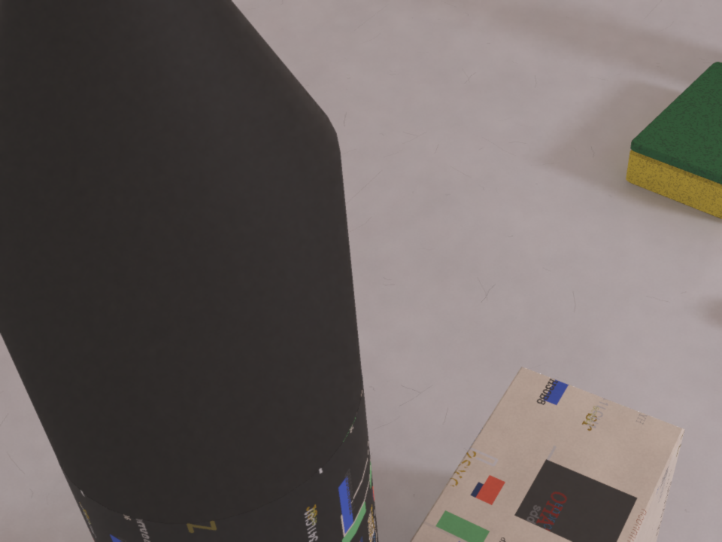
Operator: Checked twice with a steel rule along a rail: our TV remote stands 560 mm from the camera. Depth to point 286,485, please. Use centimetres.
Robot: 24.6
